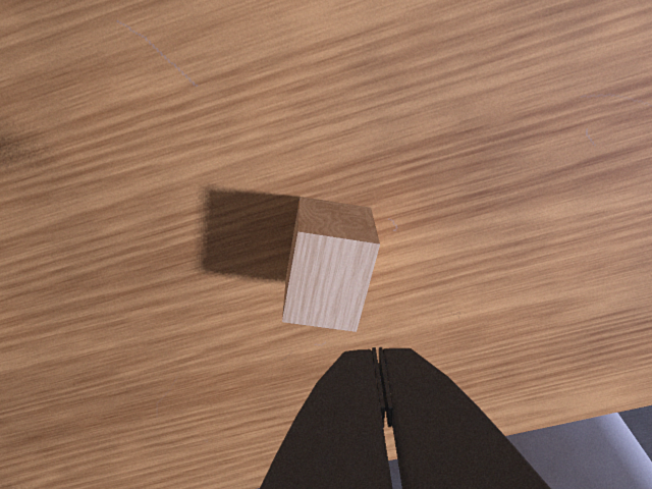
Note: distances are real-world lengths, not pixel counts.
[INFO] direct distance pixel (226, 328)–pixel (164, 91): 112 millimetres.
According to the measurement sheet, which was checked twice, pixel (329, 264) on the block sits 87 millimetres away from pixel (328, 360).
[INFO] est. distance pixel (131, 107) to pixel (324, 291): 106 millimetres.
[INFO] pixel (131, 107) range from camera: 195 millimetres.
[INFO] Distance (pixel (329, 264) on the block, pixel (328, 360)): 87 millimetres.
